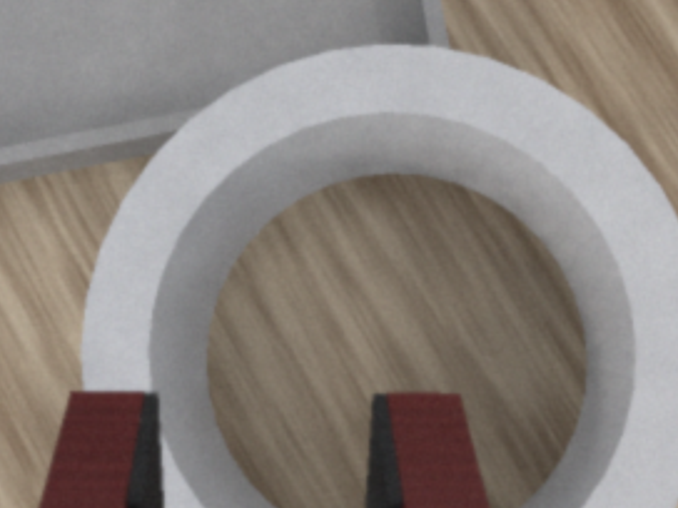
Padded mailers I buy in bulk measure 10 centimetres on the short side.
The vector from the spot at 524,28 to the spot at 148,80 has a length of 7.8 centimetres.
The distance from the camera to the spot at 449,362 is 21.6 centimetres.
